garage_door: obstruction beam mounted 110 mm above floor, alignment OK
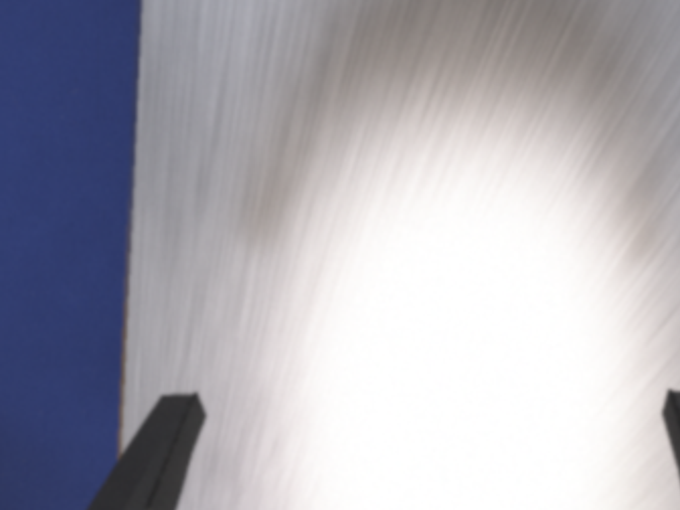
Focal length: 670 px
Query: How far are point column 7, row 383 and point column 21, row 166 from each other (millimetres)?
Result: 578 mm
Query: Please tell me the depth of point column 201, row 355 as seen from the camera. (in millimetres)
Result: 205 mm
